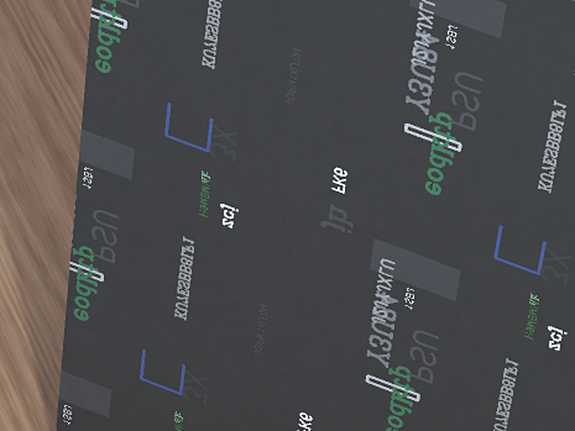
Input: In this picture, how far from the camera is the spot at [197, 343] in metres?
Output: Approx. 1.007 m.
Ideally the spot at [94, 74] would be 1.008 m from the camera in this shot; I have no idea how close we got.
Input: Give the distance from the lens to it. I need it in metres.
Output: Approx. 0.966 m.
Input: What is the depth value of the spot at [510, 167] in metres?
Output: Approx. 0.934 m.
